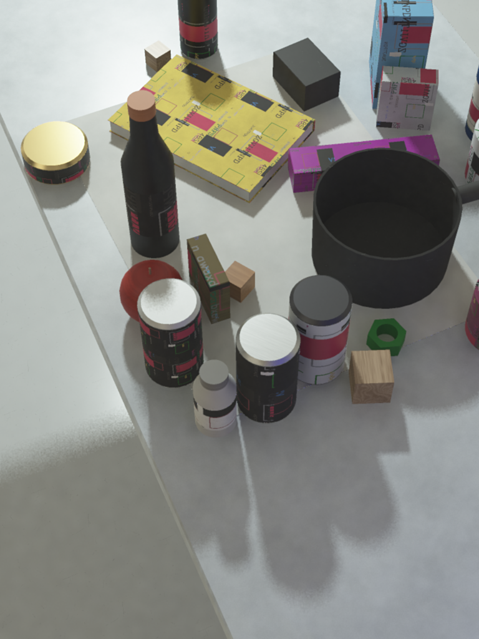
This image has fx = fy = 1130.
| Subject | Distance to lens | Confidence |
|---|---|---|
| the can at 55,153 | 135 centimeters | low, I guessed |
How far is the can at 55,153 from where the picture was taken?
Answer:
142 centimeters
